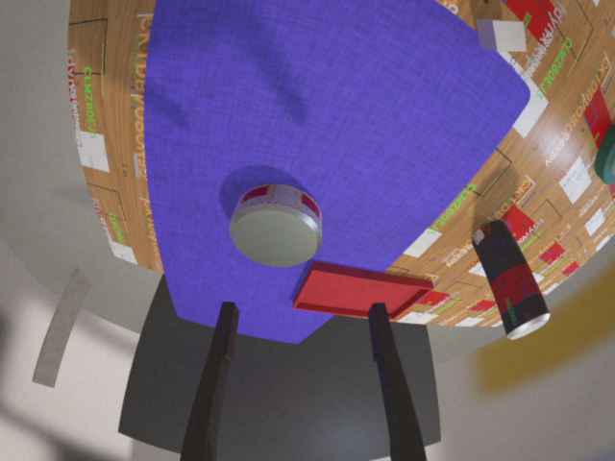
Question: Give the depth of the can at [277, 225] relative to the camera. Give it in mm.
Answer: It's about 196 millimeters away.

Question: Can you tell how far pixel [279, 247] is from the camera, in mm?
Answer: It's roughly 217 millimeters from the lens.

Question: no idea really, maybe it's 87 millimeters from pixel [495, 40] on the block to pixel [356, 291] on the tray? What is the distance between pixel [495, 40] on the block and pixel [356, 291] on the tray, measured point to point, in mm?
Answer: Approximately 331 millimeters.

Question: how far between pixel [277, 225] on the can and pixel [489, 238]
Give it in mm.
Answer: Looks like 231 millimeters.

